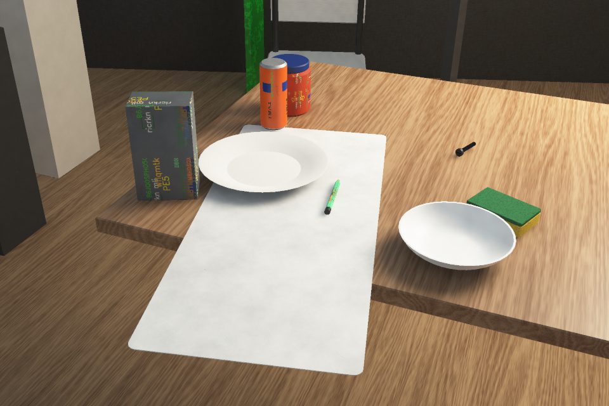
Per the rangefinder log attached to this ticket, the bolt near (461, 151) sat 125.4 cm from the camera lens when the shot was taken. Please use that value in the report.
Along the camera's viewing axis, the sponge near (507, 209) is 105.2 cm out.
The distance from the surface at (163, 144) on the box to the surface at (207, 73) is 317.7 cm.
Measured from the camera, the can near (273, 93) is 130.2 cm away.
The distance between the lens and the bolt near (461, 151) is 125.4 cm.
